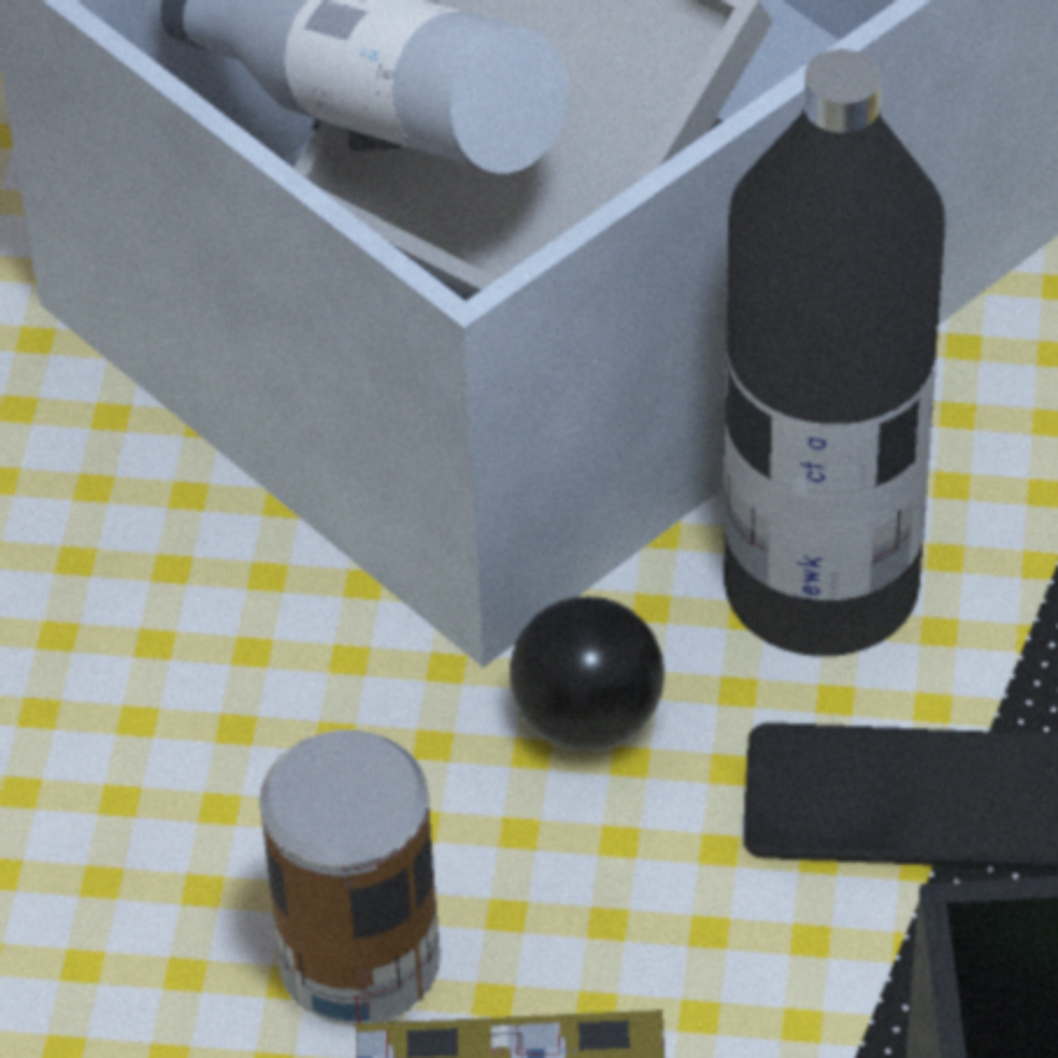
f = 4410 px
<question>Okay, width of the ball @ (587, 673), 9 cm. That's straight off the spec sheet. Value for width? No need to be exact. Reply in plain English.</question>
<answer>9 cm, as you mentioned.</answer>
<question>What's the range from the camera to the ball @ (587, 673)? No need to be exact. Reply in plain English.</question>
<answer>It's 257 cm away.</answer>
